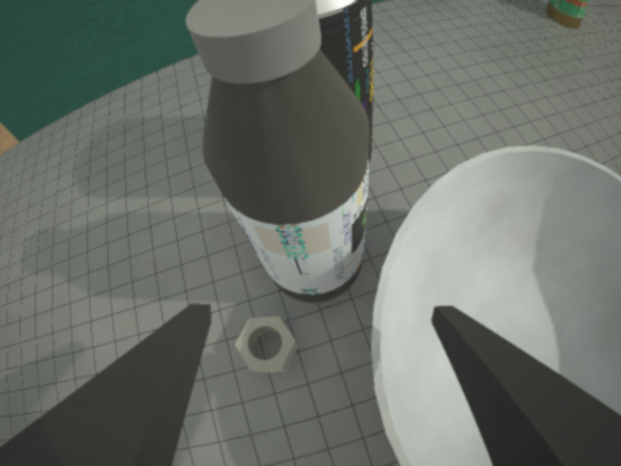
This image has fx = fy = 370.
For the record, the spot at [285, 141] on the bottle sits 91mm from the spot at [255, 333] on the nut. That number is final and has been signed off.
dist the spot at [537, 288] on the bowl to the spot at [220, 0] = 153mm.
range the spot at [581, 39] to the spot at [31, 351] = 440mm.
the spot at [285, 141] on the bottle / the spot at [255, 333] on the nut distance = 91mm.
